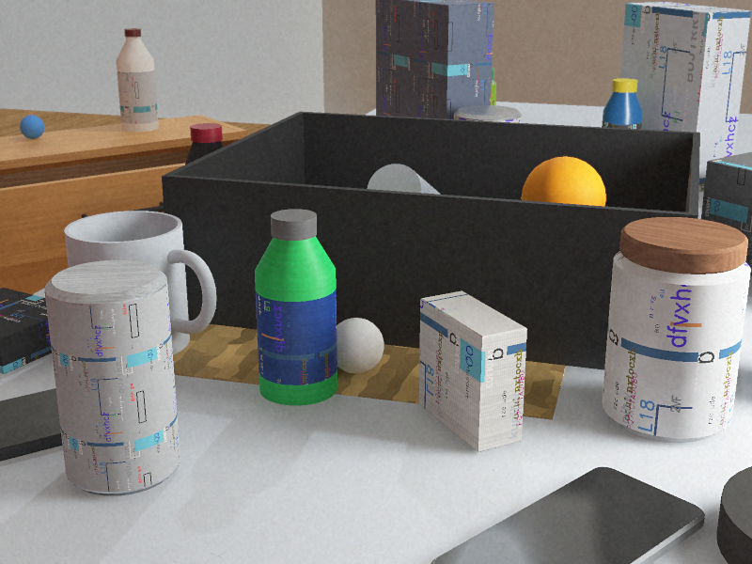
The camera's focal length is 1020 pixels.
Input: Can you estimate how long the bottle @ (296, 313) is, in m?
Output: I make the bottle @ (296, 313) about 0.131 m.
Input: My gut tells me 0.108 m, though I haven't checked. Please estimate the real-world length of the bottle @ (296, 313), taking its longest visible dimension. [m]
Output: Roughly 0.131 m at its longest.
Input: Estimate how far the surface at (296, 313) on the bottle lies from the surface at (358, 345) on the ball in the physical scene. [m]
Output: The distance is about 0.067 m.
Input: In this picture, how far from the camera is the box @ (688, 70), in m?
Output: It's roughly 1.2 m from the lens.
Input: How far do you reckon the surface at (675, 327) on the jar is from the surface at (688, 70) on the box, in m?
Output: Around 0.678 m, point to point.
